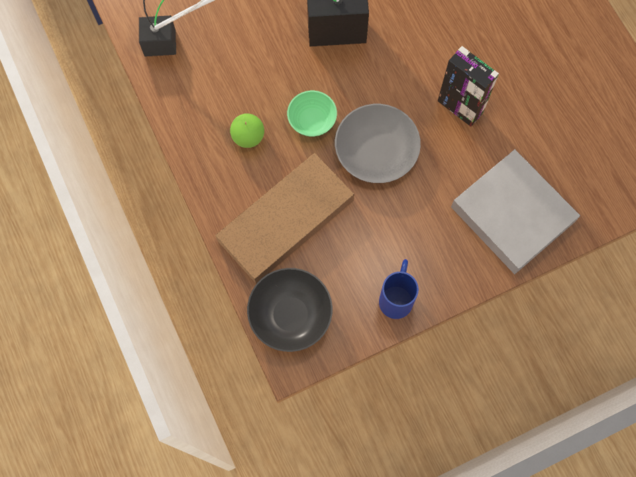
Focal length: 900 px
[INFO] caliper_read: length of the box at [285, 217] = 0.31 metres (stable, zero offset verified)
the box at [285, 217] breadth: 0.15 metres
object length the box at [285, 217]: 0.31 metres
